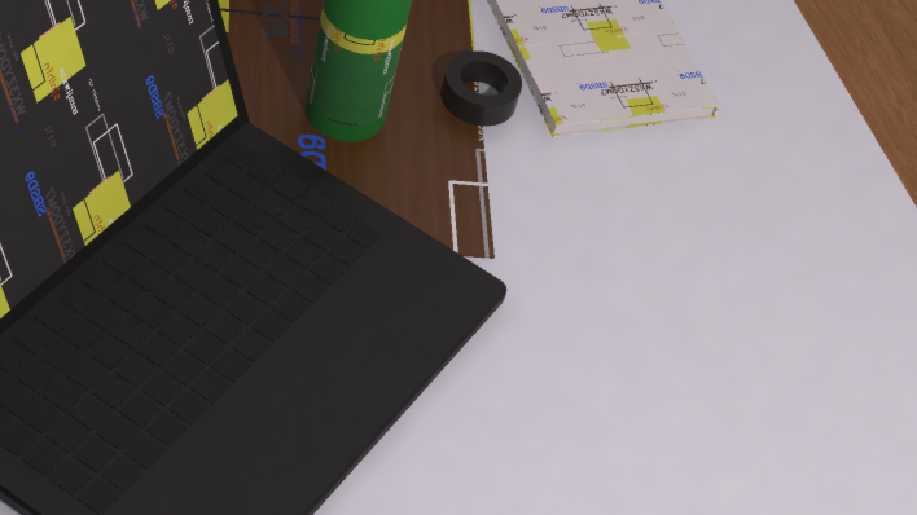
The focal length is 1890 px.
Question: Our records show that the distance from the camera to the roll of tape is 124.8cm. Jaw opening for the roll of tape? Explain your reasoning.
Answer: Depth ≈ 124.8 cm (from the question)
Endpoints: (444, 77), (516, 99)
Size in the image = √((516 - 444)² + (99 - 77)²) = 75 px
True size = depth · size in the image / focal length = 124.8 · 75 / 1890 = 5.0 cm
